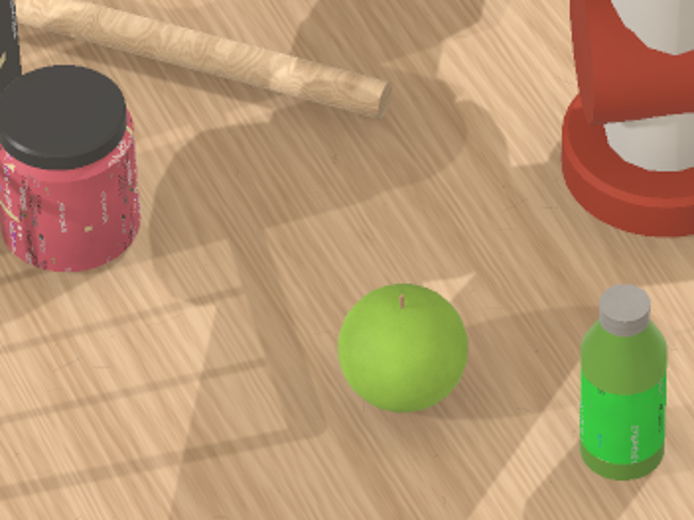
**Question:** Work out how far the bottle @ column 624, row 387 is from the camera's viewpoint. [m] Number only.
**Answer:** 3.11

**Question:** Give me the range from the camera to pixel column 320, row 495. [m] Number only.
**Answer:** 3.17

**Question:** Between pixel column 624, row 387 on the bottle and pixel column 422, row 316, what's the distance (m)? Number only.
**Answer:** 0.14

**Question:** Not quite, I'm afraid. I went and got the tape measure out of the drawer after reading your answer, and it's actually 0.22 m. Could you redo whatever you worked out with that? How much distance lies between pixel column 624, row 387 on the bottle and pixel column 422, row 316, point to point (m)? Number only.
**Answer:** 0.22

